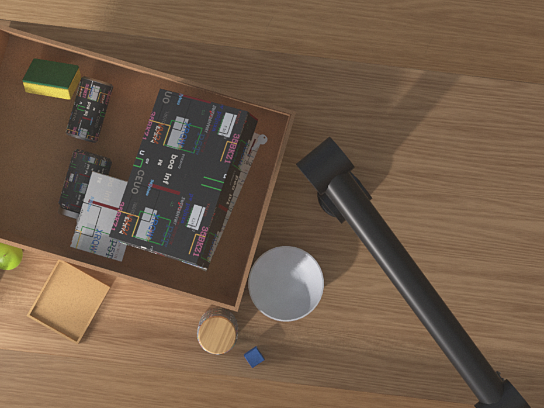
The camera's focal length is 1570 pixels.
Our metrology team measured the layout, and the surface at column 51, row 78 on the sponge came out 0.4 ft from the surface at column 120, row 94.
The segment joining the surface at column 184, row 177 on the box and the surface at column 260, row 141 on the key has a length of 0.7 ft.
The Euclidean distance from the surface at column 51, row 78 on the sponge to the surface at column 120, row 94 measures 0.4 ft.
